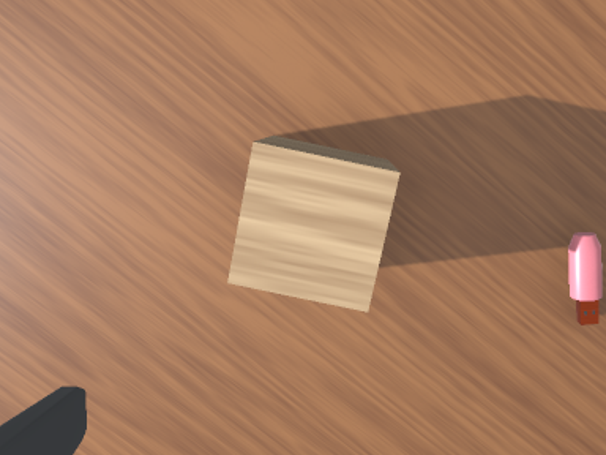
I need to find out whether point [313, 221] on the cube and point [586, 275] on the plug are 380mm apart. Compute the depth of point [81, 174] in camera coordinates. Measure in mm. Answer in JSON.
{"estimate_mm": 244}
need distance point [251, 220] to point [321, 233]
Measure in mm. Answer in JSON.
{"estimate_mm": 25}
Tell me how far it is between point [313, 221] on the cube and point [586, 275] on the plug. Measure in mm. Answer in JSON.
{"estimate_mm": 129}
